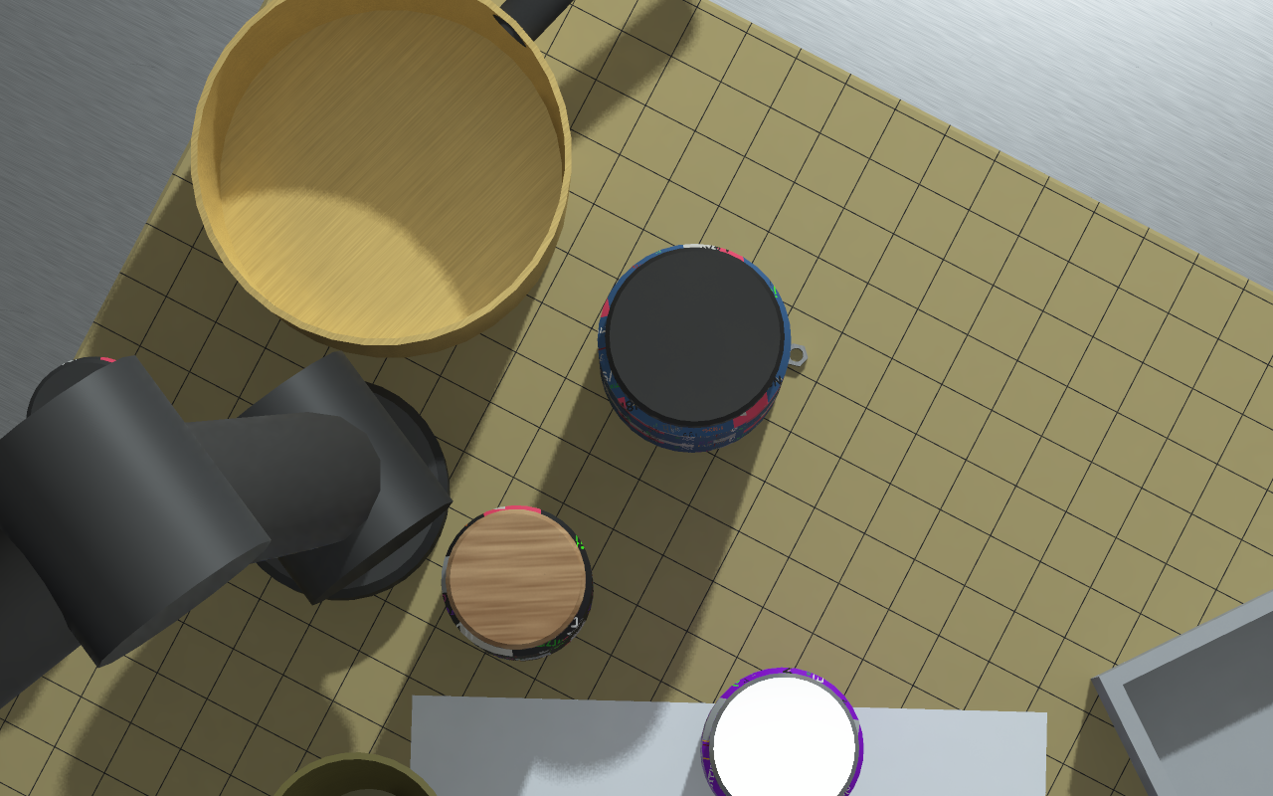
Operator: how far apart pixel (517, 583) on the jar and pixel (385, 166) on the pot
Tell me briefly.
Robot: About 0.23 meters, straight-line.
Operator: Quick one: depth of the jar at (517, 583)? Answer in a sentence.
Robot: Its depth is about 2.23 meters.
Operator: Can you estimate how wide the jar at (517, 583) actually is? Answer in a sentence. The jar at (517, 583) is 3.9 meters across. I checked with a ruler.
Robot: It looks closer to 0.07 meters, so I'd double-check that 3.9 meters.
